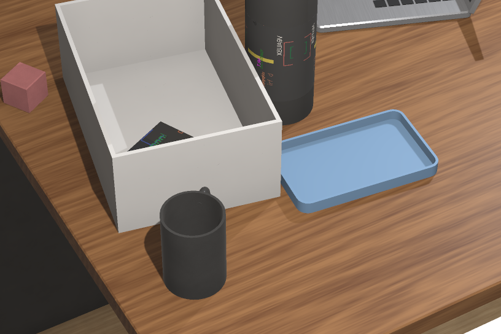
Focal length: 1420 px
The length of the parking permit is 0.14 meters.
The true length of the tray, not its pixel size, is 0.19 meters.
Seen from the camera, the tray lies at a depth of 1.74 meters.
